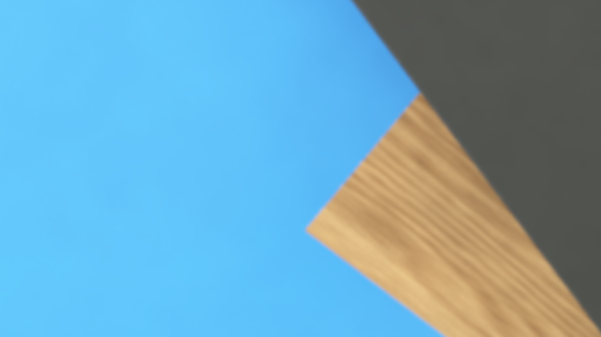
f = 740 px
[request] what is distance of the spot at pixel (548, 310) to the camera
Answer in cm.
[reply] 22.1 cm.
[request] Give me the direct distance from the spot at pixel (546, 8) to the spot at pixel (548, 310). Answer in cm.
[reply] 10.1 cm.
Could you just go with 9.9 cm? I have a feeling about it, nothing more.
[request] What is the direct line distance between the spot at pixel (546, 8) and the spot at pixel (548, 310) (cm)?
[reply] 10.1 cm.
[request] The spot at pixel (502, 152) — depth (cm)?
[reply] 17.2 cm.
